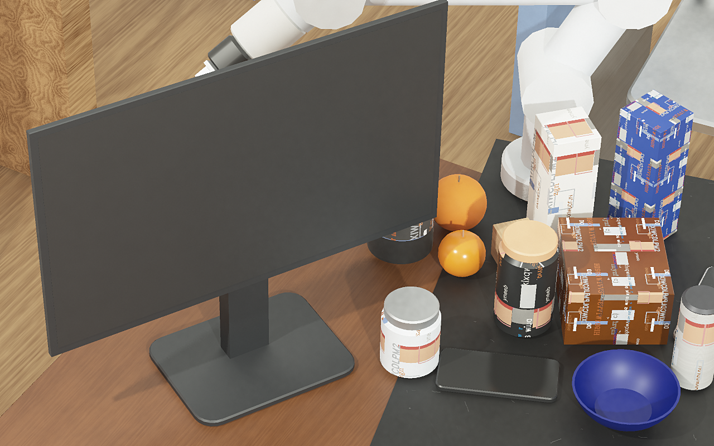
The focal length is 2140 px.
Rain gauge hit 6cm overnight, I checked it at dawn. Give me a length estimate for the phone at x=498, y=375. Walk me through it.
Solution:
Distance from the camera ≈ 264.4 cm
Edge pixels: (438, 368), (558, 381)
Span in pixels = √((558 − 438)² + (381 − 368)²) = 121 px
Real span = distance from the camera × span in pixels ÷ focal length = 264.4 × 121 ÷ 2140 = 14.9 cm
